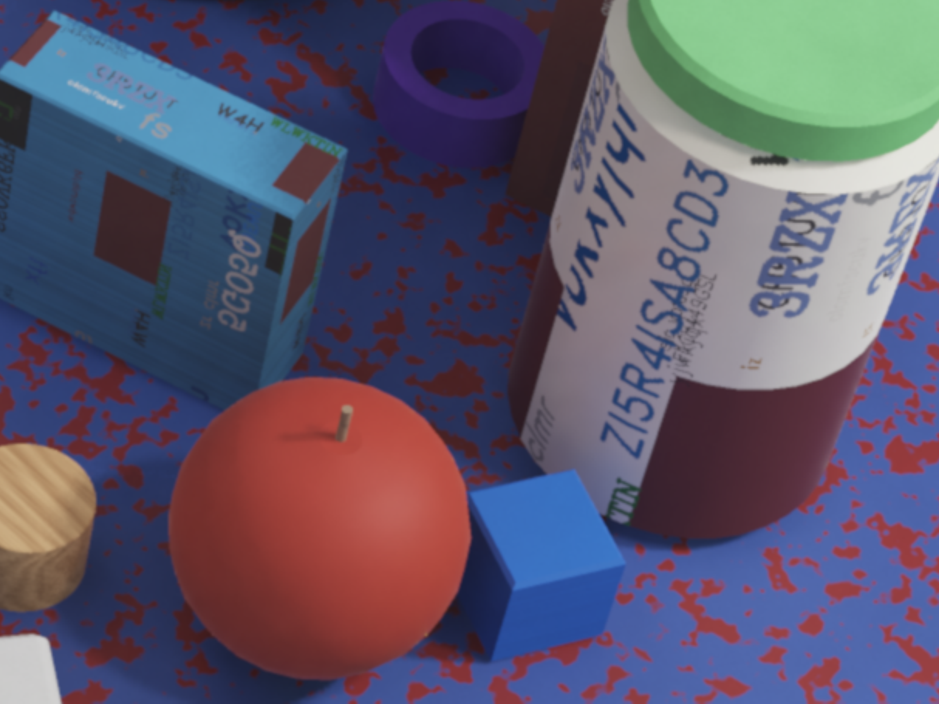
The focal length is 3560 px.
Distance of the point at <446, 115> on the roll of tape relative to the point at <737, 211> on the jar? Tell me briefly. 6.7 in or so.
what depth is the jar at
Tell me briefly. Close to 31.9 in.
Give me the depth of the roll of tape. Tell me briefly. Estimated at 38.1 in.
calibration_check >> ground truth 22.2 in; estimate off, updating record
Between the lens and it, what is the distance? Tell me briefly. It's 22.2 in away.
